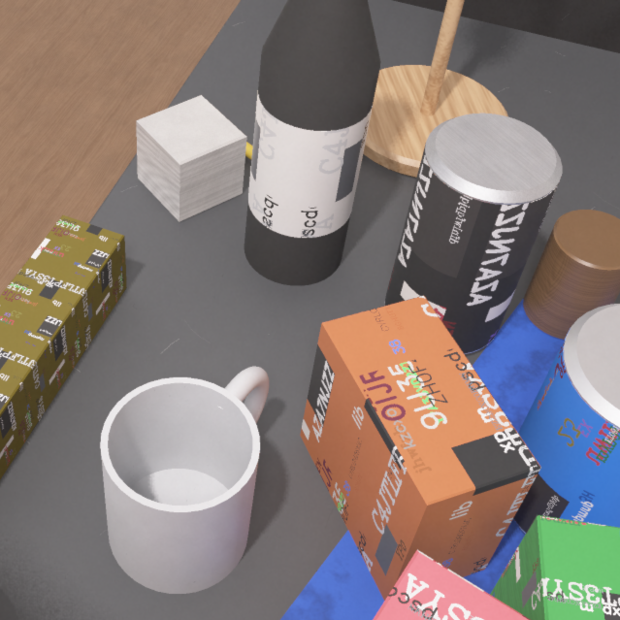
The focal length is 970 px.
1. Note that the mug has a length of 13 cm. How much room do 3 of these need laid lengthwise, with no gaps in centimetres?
39 cm
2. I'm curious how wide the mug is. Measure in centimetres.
approximately 8.4 cm
